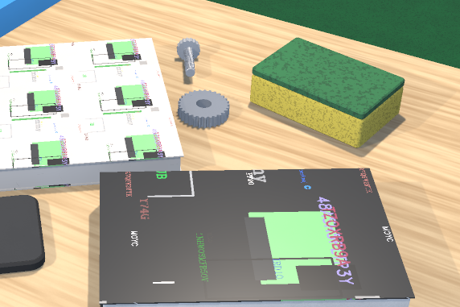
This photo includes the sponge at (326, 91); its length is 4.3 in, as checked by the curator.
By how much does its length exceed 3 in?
1.3 in

